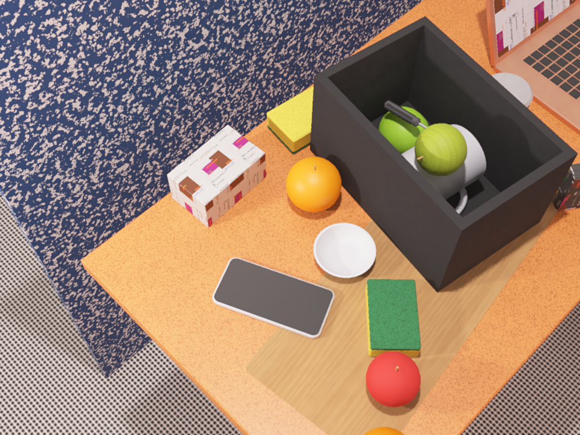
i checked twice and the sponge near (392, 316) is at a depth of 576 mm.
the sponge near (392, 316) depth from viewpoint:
576 mm
